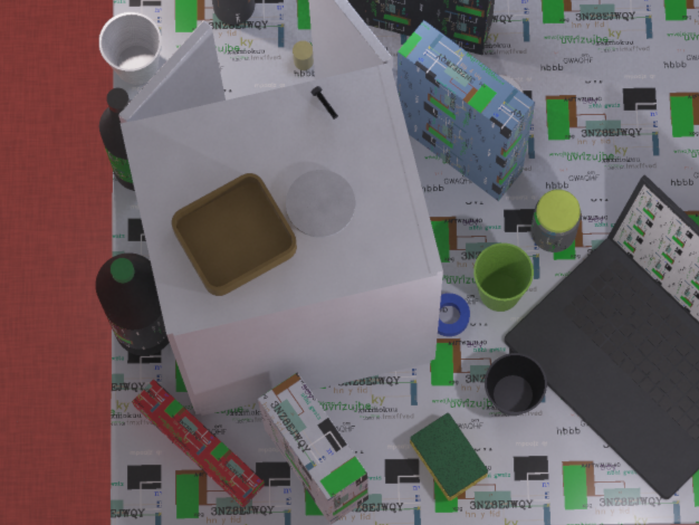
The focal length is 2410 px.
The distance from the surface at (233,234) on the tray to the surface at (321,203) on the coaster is 0.1 m.
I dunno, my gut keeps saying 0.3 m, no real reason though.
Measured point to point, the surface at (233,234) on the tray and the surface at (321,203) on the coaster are 0.1 m apart.
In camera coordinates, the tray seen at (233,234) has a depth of 3 m.
